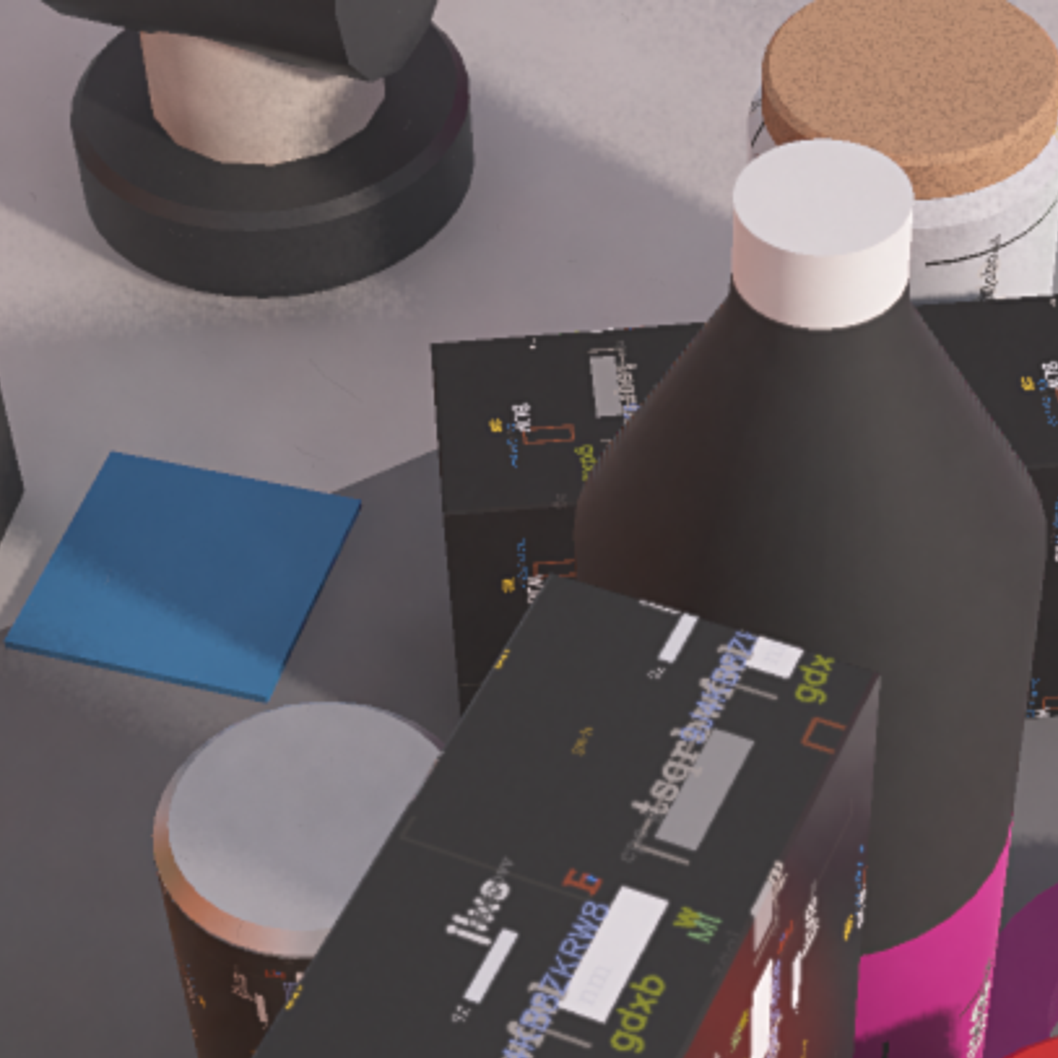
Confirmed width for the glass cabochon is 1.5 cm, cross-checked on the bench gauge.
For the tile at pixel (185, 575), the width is 8.1 cm.
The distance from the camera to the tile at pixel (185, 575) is 88.6 cm.
